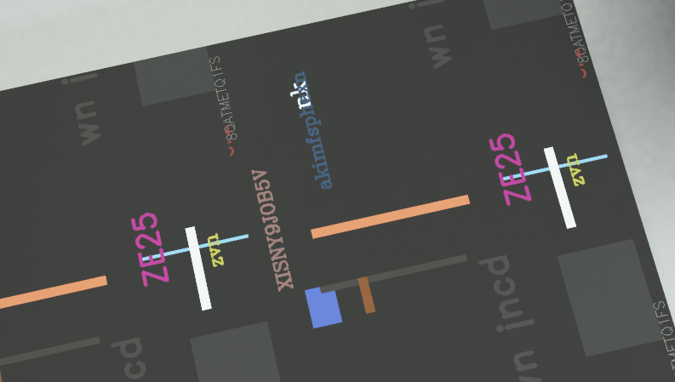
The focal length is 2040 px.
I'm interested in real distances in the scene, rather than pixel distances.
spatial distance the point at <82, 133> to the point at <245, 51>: 4.7 centimeters
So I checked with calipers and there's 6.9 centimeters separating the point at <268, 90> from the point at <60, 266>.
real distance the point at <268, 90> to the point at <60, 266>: 6.9 centimeters
